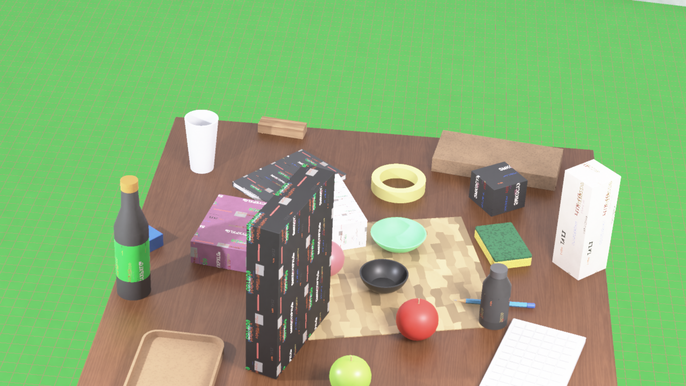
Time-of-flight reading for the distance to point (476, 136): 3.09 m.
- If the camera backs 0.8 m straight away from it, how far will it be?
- 3.89 m
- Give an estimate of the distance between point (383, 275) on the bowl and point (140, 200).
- around 1.6 m
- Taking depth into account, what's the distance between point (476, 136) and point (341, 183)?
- around 0.37 m
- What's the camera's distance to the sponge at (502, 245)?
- around 2.77 m
